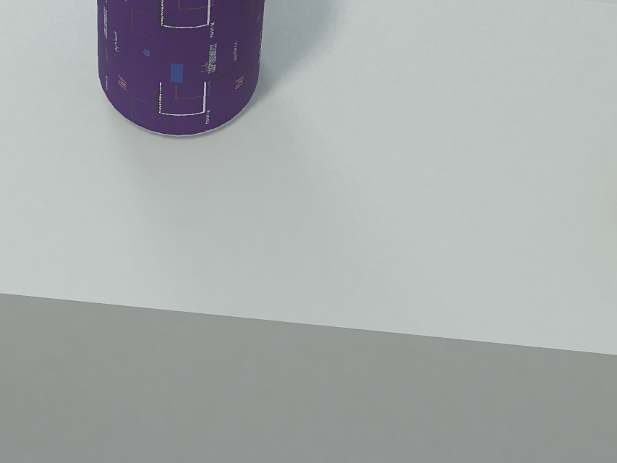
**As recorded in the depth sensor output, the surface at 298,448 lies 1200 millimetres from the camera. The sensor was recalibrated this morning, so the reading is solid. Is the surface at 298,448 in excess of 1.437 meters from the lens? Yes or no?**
no

